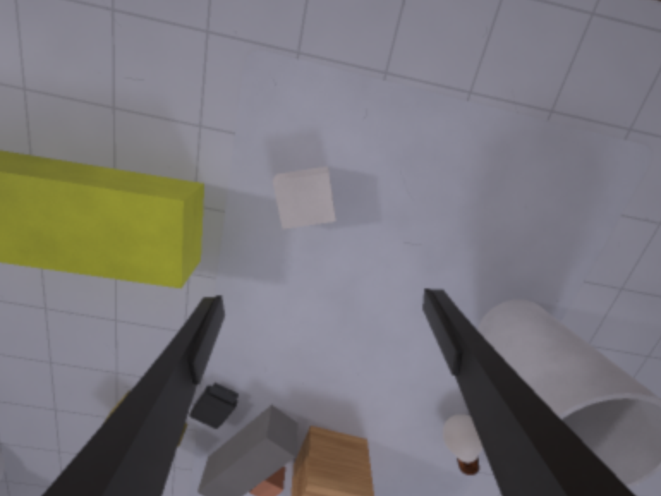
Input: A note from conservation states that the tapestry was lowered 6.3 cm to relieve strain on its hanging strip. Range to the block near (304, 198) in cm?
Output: 21.7 cm
